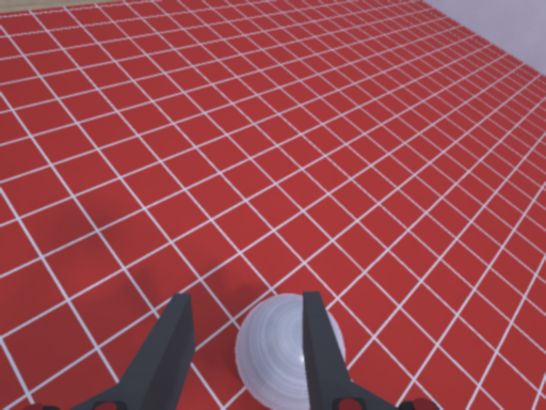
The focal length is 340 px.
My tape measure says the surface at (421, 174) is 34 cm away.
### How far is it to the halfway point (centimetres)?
That comes to 17 cm.

